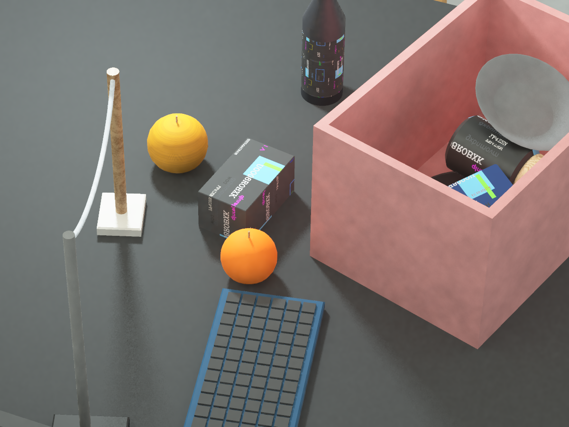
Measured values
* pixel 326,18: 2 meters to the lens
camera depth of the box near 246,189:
1.91 meters
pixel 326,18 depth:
2 meters
